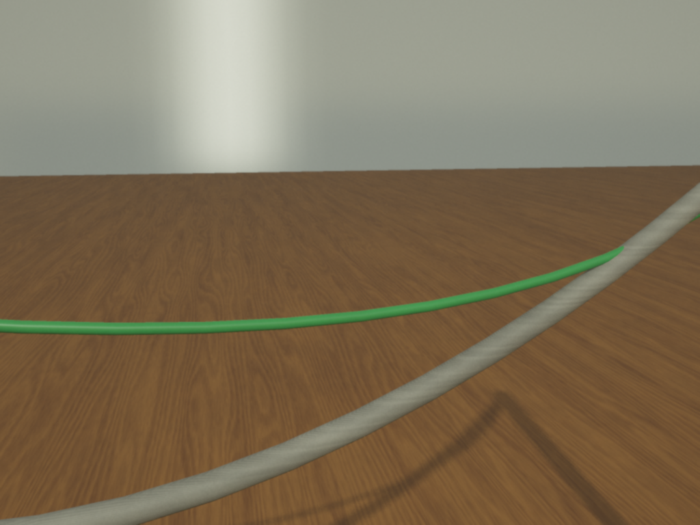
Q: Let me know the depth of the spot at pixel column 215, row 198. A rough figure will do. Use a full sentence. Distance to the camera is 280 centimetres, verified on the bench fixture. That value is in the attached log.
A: The z-distance from the camera to the spot at pixel column 215, row 198 is 280 centimetres.
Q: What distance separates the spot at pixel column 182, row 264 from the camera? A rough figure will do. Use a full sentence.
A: The depth of the spot at pixel column 182, row 264 is 154 centimetres.
